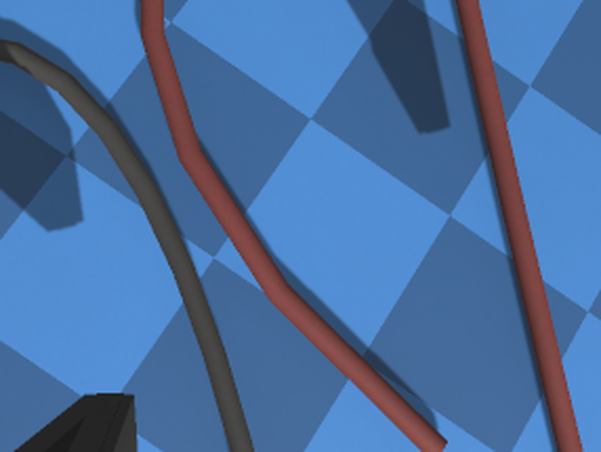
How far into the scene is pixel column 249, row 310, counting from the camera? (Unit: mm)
136

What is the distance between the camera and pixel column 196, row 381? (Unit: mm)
133

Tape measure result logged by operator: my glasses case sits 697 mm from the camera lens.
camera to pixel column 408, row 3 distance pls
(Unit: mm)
151

